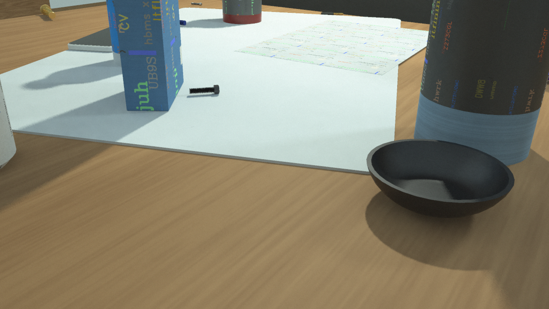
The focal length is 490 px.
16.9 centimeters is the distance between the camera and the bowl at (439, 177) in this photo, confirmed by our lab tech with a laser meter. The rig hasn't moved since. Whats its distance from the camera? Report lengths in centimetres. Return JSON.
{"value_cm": 16.9}
